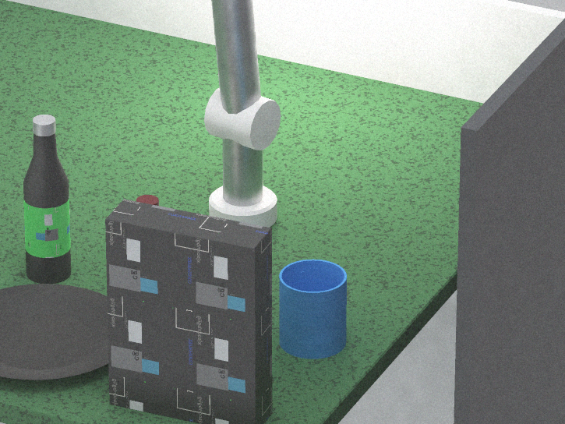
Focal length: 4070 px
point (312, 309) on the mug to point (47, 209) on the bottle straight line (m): 0.4
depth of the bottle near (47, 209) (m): 5.4
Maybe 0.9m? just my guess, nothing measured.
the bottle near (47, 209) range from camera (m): 5.4
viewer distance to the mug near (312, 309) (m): 5.2
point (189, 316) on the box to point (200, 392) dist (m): 0.1
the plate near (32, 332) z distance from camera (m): 5.3
